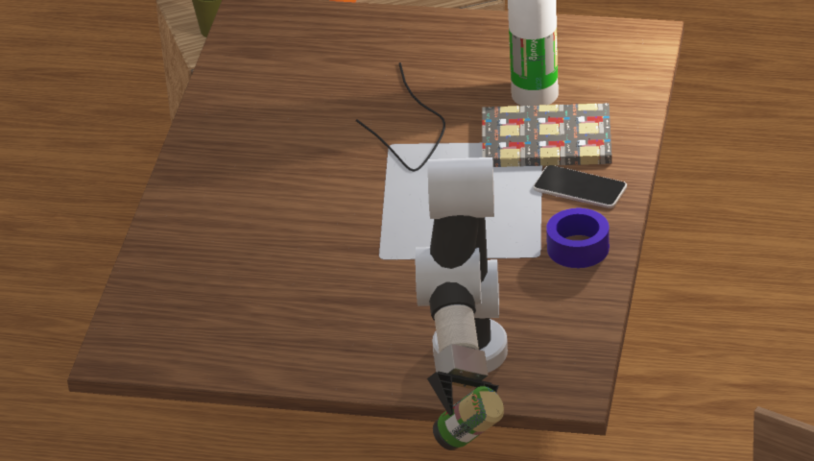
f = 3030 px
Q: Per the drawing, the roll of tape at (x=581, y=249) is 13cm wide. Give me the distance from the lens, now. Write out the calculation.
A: True size = 13.0 cm (from the question)
Edges: (547, 238), (609, 238)
Size in the image = 609 - 547 = 62 px
Distance = focal length × true size / size in the image = 3030 × 13.0 / 62 = 635.3 cm
